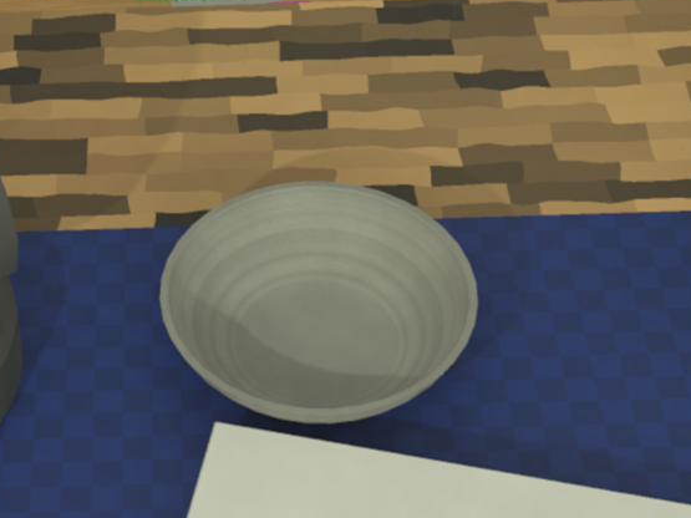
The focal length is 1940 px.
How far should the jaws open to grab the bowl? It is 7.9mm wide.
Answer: It looks closer to 124mm, so I'd double-check that 7.9mm.
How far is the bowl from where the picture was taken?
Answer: Approximately 807mm
